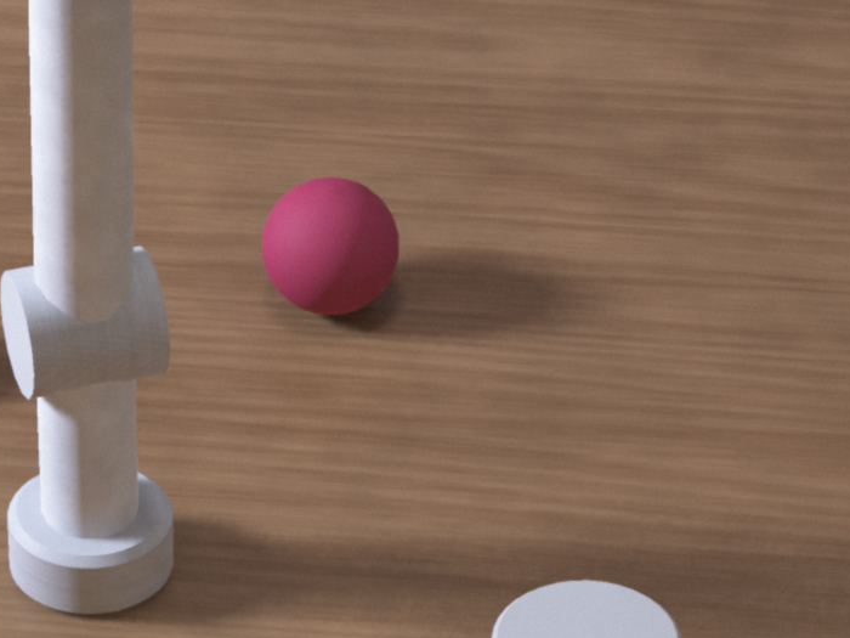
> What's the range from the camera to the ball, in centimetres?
263 centimetres.
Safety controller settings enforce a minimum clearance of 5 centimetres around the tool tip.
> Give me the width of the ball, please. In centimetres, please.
7 centimetres.
